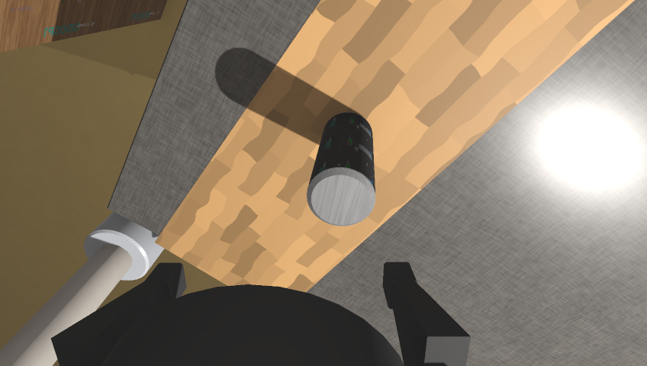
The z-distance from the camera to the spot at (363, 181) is 0.266 metres.
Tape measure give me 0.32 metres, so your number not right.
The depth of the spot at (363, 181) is 0.32 metres.
